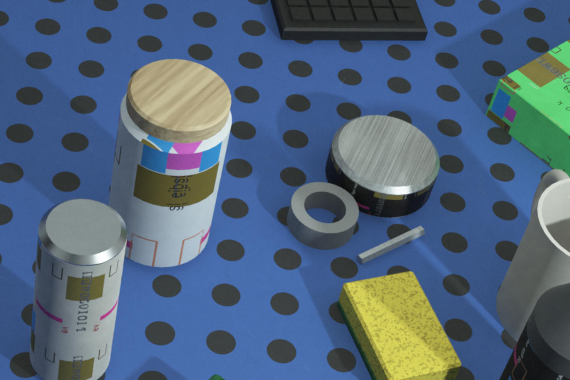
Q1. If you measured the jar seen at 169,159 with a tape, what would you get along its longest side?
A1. Estimated 15.2 centimetres.

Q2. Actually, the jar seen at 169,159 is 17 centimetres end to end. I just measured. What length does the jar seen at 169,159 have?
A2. From what you told me, 17 centimetres.

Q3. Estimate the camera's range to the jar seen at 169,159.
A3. The depth is 103.5 centimetres.

